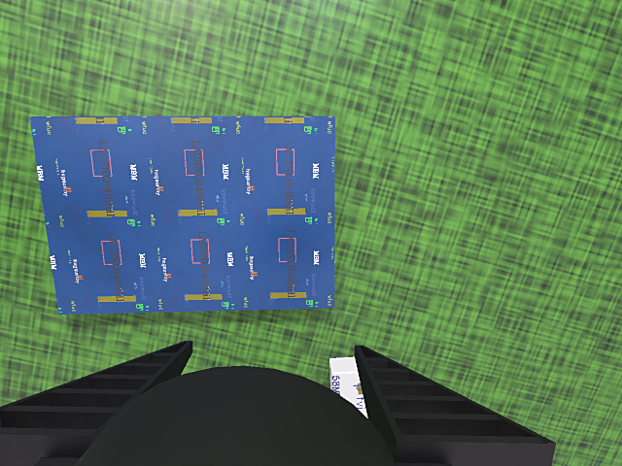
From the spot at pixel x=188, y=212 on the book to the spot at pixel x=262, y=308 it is 8.7 cm.
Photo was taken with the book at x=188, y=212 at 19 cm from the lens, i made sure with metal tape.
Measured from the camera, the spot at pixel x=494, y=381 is 22.8 cm away.
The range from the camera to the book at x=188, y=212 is 19 cm.
